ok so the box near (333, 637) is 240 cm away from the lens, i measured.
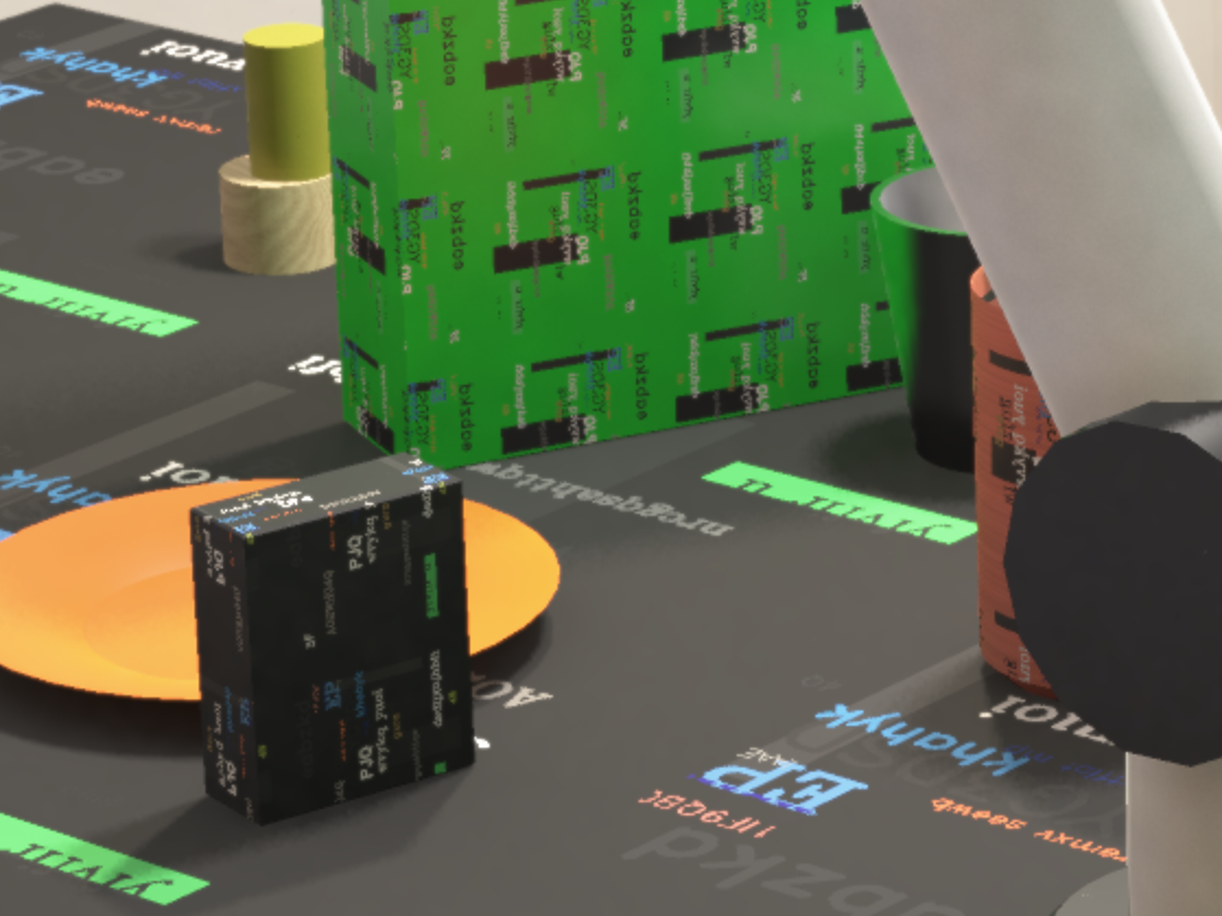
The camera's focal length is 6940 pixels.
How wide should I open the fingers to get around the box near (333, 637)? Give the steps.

Depth = 240.0 cm, as given
Edge pixels: (196, 647), (469, 631)
Size in the image = √((469 - 196)² + (647 - 631)²) = 273 px
Real size = depth · size in the image / focal length = 240.0 · 273 / 6940 = 9.4 cm
